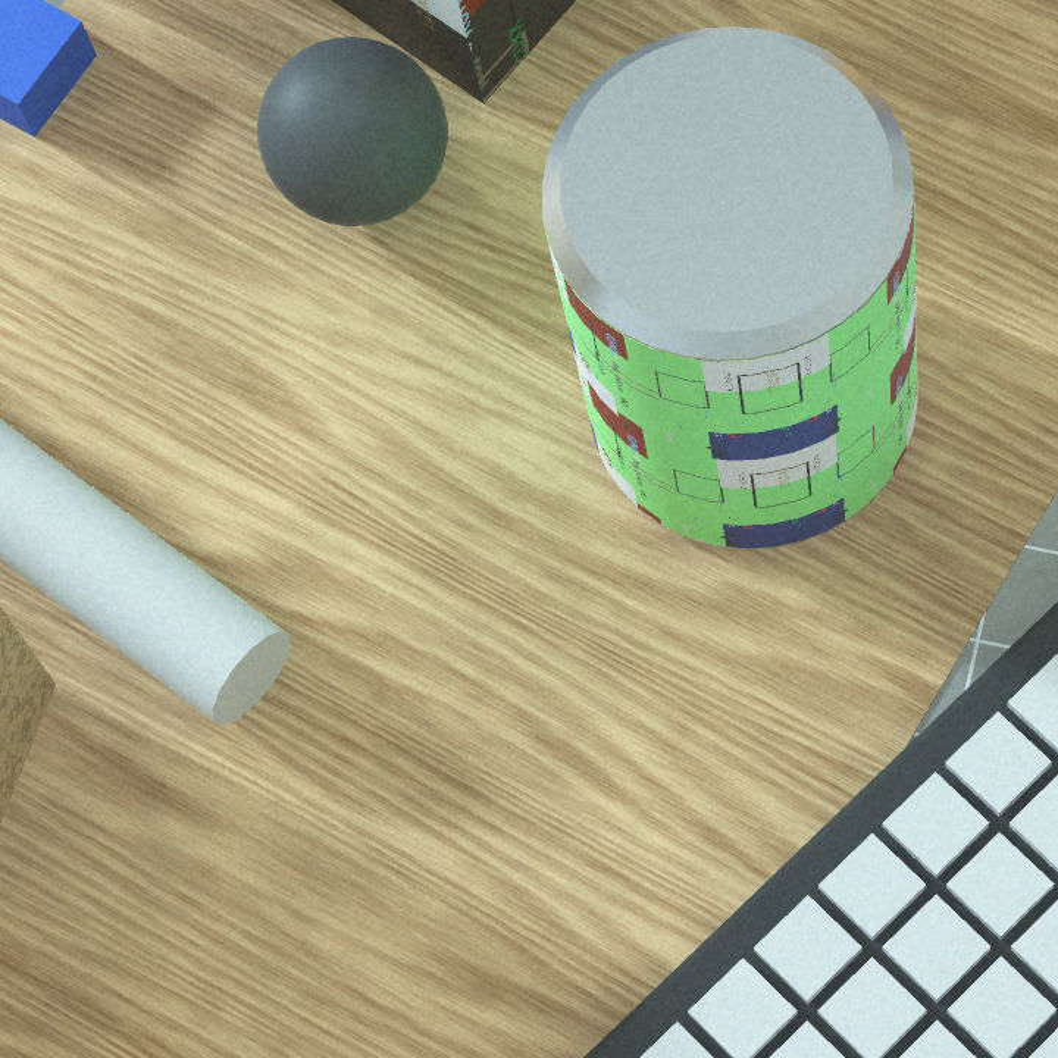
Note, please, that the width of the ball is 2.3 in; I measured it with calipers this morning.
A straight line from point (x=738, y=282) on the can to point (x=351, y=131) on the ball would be 7.4 in long.
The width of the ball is 2.3 in.
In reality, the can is 3.9 in wide.
